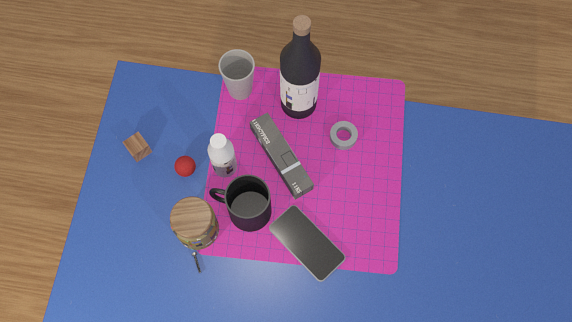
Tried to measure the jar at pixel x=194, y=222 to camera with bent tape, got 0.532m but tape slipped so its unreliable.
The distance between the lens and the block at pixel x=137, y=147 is 1.212m.
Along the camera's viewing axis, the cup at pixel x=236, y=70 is 1.27m out.
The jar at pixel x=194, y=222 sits 1.092m from the camera.
